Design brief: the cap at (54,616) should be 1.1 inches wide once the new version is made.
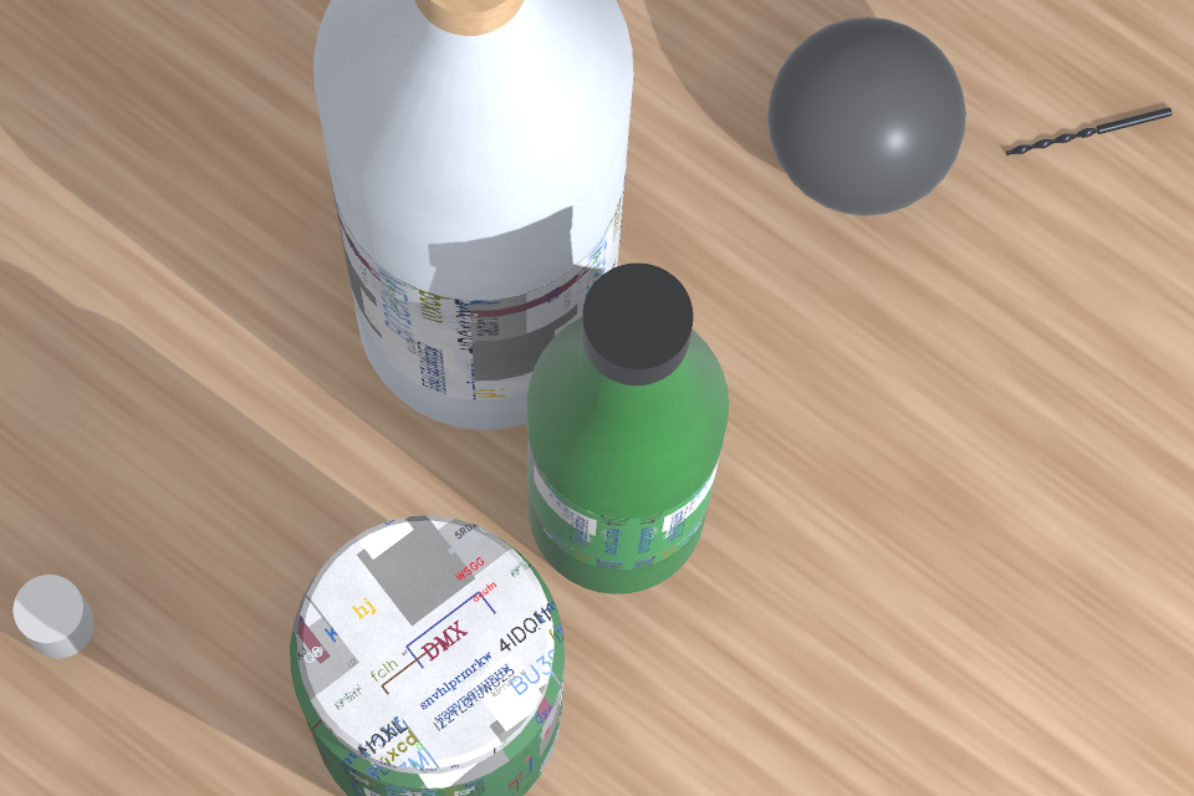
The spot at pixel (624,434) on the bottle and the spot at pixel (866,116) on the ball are 7.5 inches apart.
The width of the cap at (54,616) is 0.9 inches.
